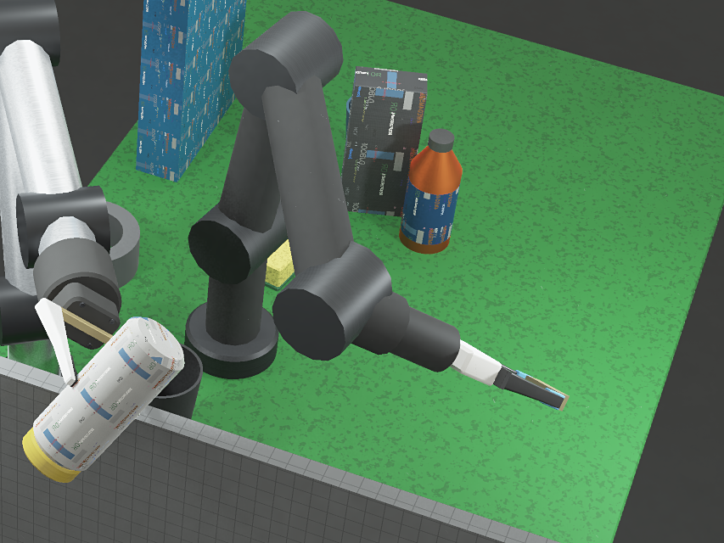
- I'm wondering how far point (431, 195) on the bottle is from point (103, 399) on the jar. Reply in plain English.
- Estimated: 0.77 meters.
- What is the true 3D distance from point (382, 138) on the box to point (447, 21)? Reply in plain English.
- Around 0.47 meters, point to point.
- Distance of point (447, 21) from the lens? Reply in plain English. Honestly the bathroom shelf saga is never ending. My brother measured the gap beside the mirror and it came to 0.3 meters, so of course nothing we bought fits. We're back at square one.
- I'd estimate 2.75 meters.
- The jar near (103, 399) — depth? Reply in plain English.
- About 1.62 meters from the camera.
